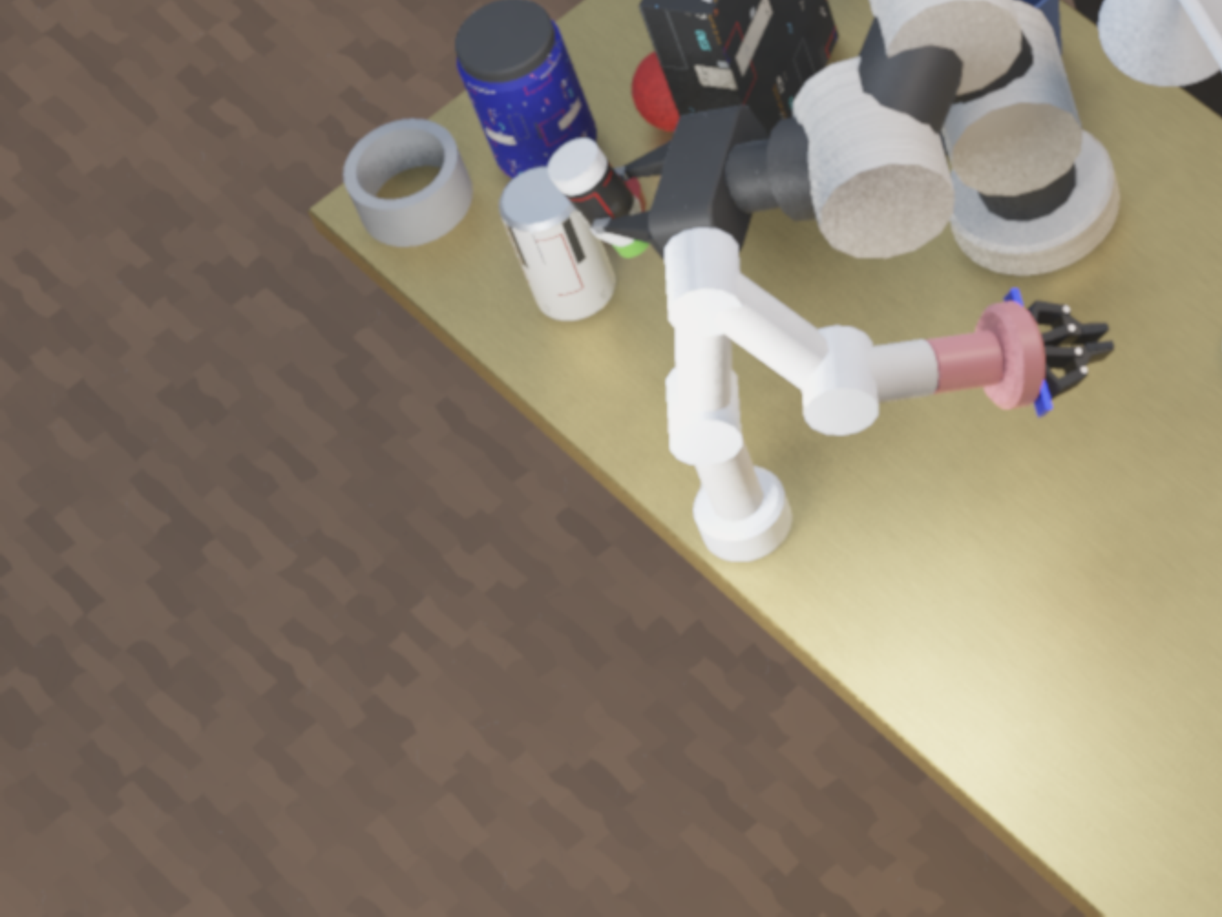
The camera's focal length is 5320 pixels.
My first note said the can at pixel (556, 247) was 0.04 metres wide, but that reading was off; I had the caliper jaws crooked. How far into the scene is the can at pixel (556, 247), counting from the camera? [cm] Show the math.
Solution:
Actual size ≈ 6.0 cm
Edges: (519, 259), (588, 230)
Apparent size = √((588 − 519)² + (259 − 230)²) = 75 px
Depth = focal length × actual size / apparent size = 5320 × 6.0 / 75 = 425.6 cm
